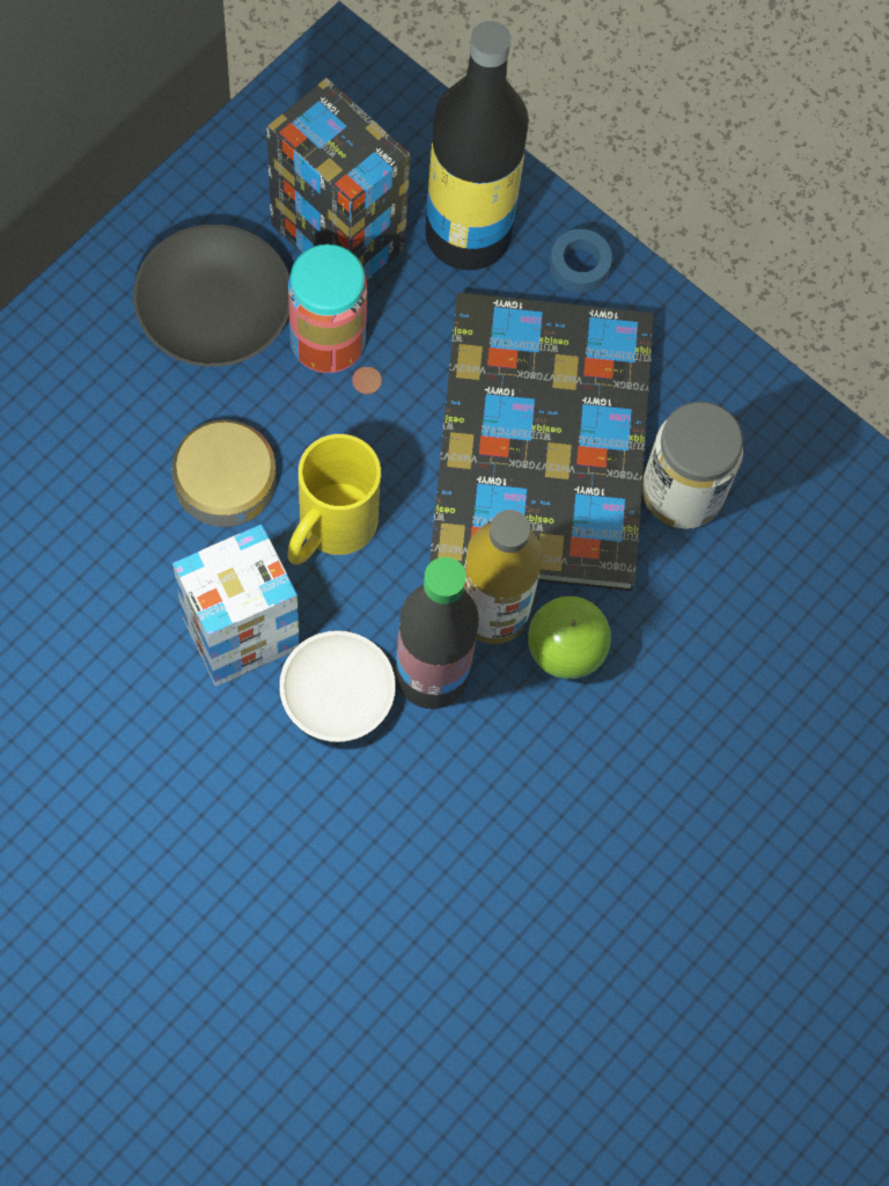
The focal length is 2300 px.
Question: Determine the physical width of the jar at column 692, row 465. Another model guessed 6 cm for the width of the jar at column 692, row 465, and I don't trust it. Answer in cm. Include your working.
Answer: Distance from the camera ≈ 184.8 cm
Edge pixels: (653, 447), (731, 481)
Apparent span = √((731 − 653)² + (481 − 447)²) = 85 px
Actual span = distance from the camera × apparent span / focal length = 184.8 × 85 / 2300 = 6.8 cm
